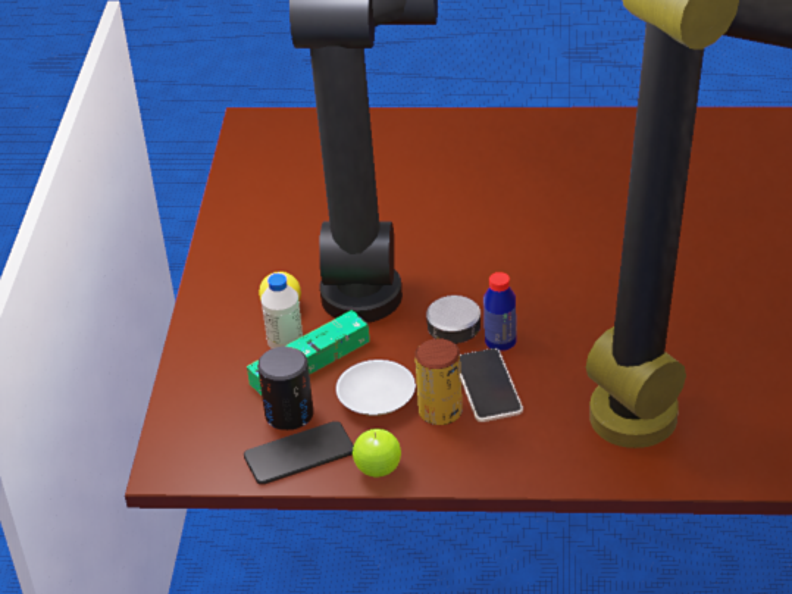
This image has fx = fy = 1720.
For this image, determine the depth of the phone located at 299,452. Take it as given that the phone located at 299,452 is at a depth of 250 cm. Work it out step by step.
Depth: about 250.0 cm (given)
Answer: 250.0 cm
